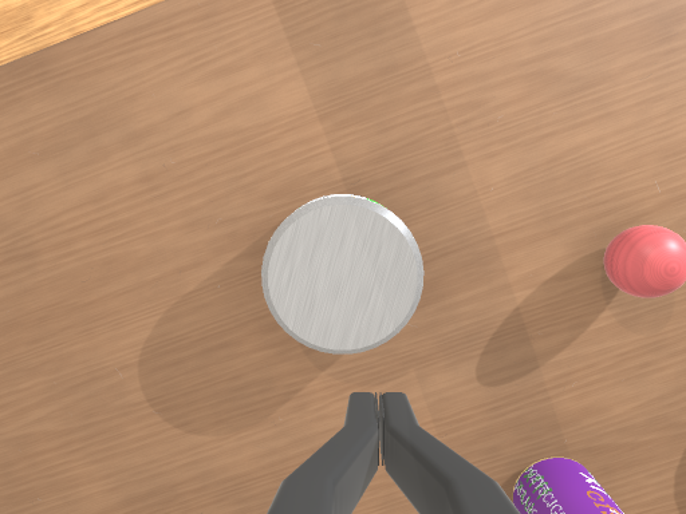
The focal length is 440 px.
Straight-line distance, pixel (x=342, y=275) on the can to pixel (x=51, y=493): 24.7 centimeters.
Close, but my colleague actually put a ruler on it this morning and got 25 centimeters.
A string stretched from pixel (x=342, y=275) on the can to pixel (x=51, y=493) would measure 25 centimeters.
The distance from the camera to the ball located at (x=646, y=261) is 22.5 centimeters.
